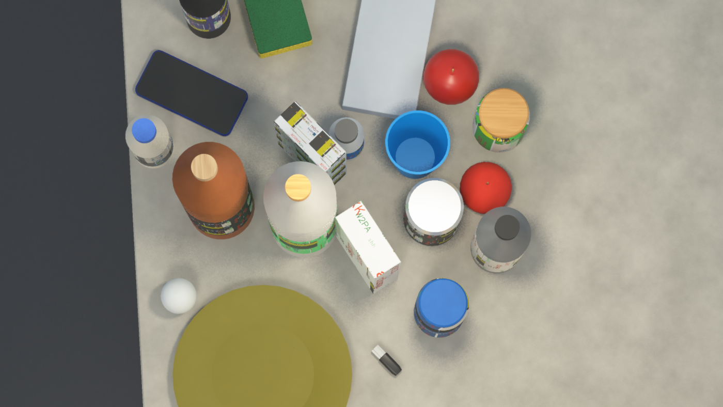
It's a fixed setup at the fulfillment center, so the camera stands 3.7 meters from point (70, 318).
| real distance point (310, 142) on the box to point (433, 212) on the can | 0.19 meters. |
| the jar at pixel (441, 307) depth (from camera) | 2.67 meters. |
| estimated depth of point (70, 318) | 3.7 meters. |
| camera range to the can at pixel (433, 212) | 2.71 meters. |
